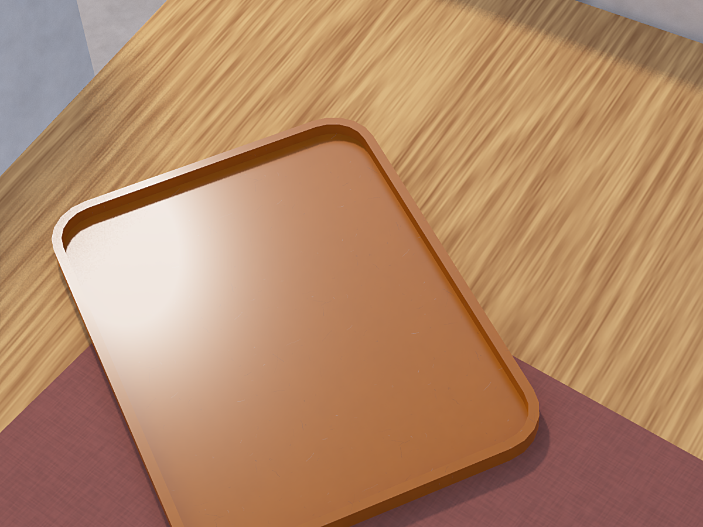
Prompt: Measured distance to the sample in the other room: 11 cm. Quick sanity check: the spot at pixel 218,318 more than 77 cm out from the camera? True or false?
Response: True

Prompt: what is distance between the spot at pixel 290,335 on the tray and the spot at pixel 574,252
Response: Looks like 18 cm.

